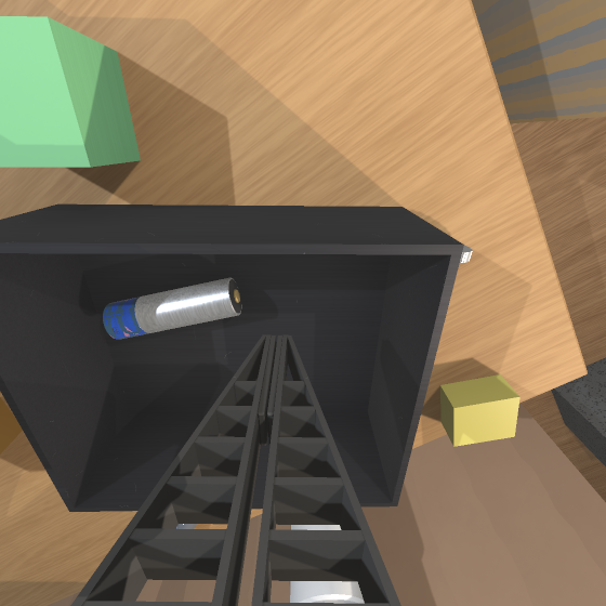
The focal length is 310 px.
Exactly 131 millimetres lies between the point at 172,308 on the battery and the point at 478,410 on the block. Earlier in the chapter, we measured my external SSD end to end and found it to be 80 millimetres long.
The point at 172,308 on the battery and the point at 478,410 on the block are 131 millimetres apart.
